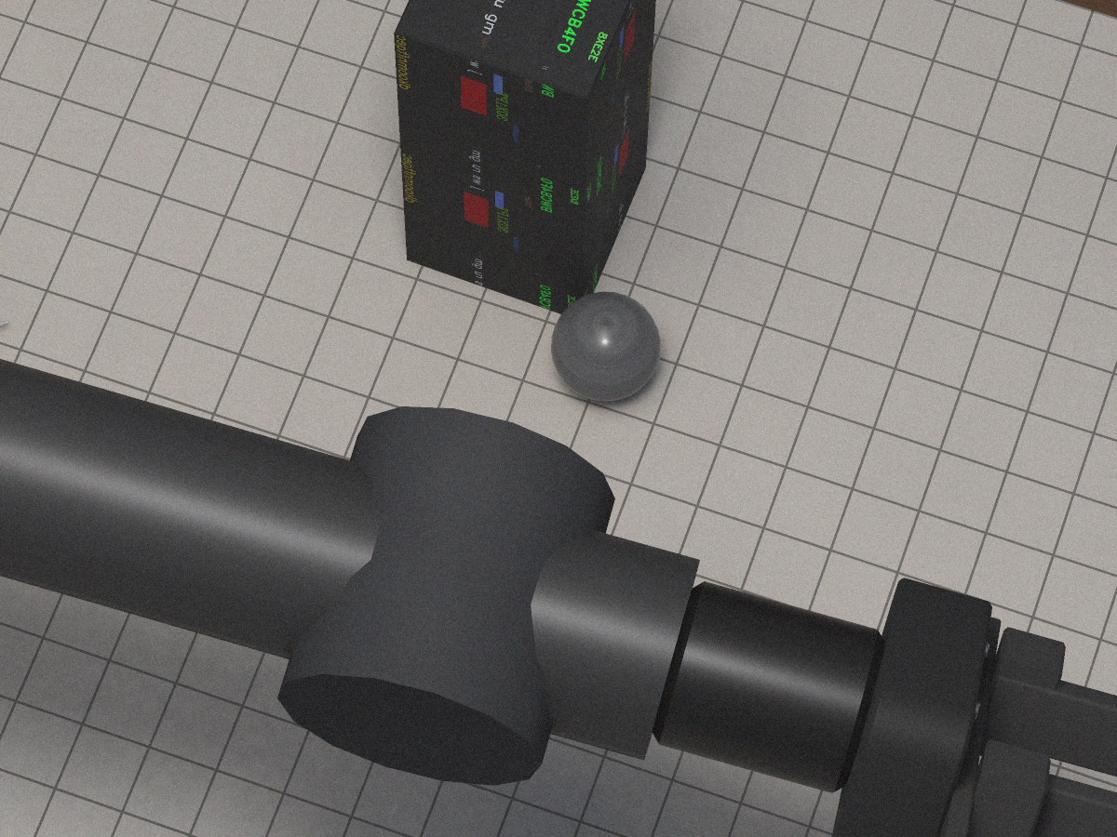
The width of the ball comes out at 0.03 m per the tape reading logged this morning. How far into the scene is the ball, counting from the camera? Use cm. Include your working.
Real size = 3.0 cm (given)
Edge pixels: (551, 346), (659, 346)
Size in the image = 659 - 551 = 108 px
Focal length: about 4200 px
Depth = focal length * real size / size in the image = 4200 * 3.0 / 108 = 116.7 cm
